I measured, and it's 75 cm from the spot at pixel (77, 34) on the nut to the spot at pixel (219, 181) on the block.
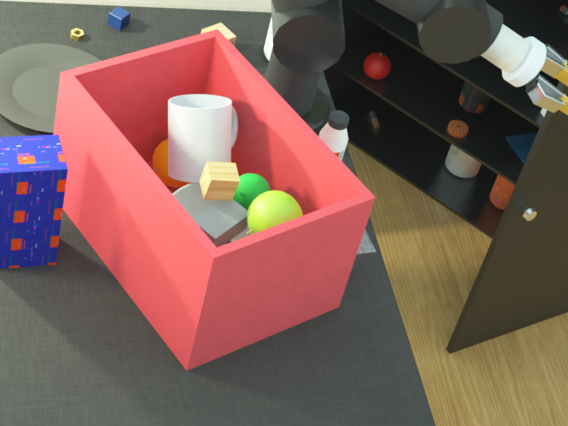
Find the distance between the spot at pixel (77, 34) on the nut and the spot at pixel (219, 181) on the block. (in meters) 0.75
